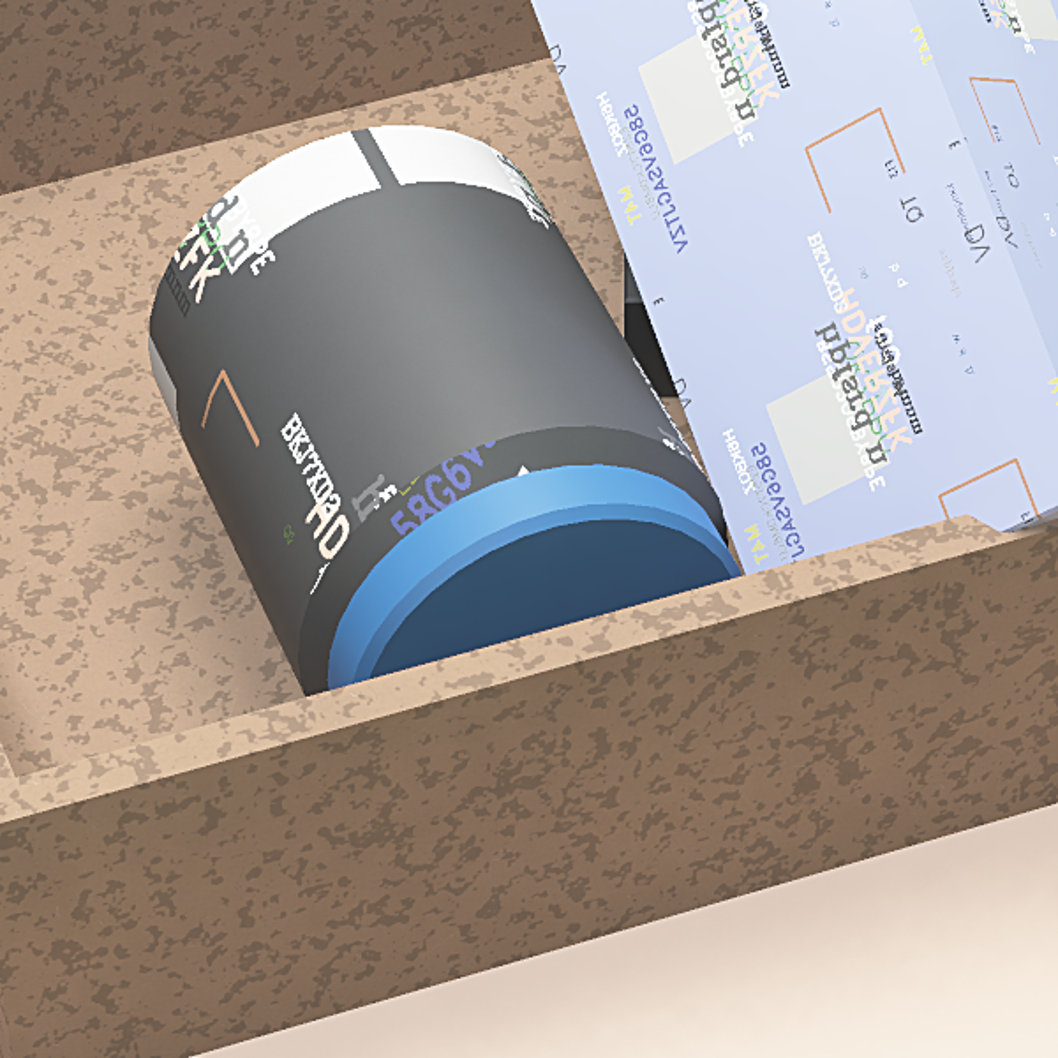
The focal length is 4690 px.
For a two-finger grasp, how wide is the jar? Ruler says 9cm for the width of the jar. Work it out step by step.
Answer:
True span = 9.0 cm, as given
Answer: 9.0 cm
